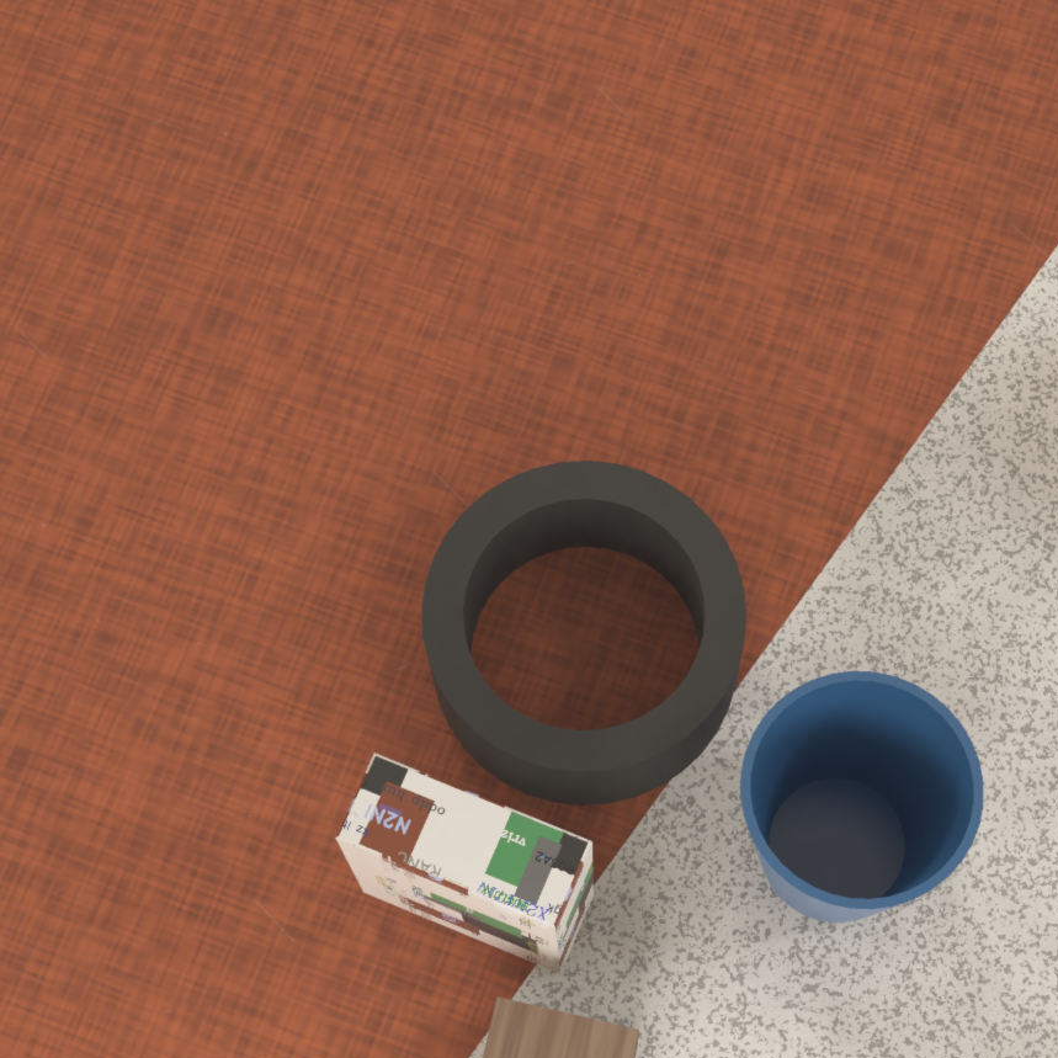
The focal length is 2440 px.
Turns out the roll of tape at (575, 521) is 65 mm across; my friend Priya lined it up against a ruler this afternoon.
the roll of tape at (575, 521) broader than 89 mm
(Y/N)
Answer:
N
